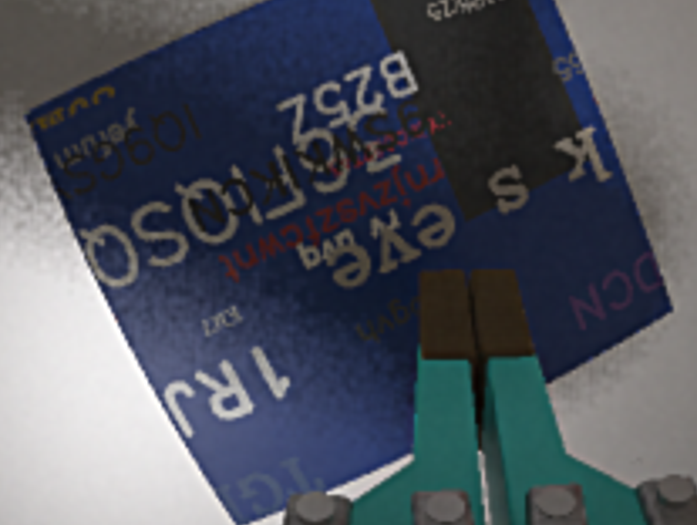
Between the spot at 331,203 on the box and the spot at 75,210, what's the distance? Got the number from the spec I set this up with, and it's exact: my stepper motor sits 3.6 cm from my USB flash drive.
about 5.5 cm
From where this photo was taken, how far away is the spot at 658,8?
about 16.5 cm
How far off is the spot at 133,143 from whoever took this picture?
about 13.7 cm
